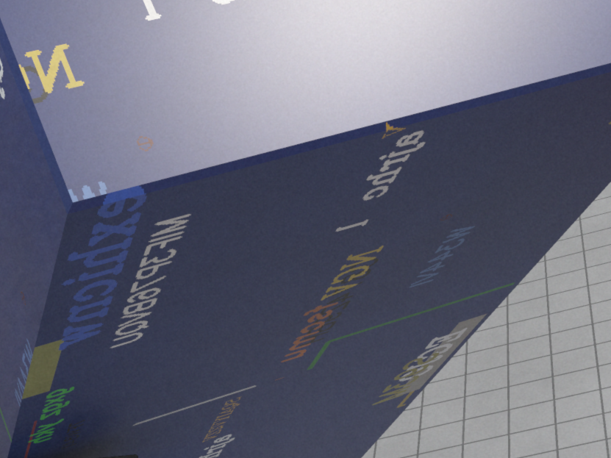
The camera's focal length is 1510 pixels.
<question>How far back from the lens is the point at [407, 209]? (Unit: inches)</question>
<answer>roughly 7.9 in</answer>
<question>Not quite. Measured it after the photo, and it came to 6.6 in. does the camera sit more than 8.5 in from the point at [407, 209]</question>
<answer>no</answer>
